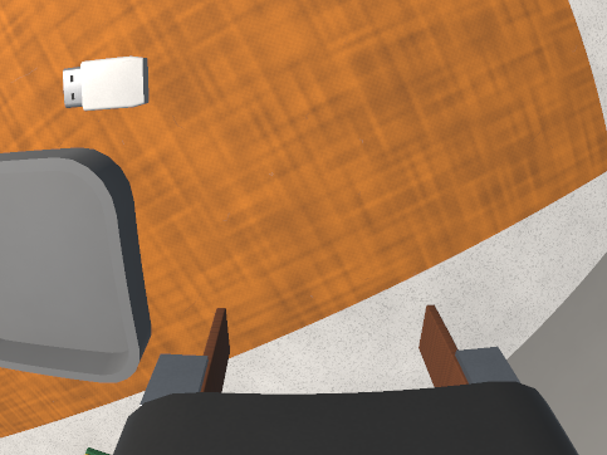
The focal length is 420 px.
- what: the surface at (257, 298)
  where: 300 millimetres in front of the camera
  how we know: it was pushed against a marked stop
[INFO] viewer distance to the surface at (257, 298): 300 millimetres
